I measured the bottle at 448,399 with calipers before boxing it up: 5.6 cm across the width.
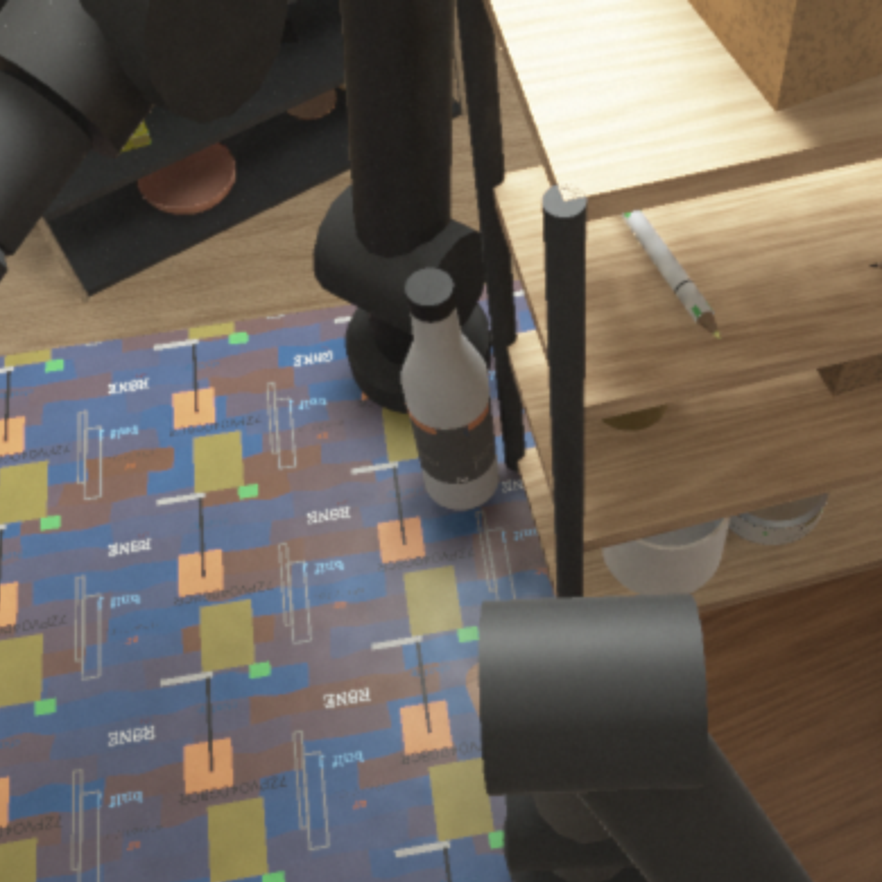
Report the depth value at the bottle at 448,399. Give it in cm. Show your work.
Actual size = 5.6 cm (given)
Opposite edges: (406, 396), (486, 380)
Size in pixels = sqrt((486 - 406)^2 + (396 - 380)^2) = 82 px
Focal length: about 1160 px
Distance from the camera = focal length * actual size / size in pixels = 1160 * 5.6 / 82 = 79.2 cm
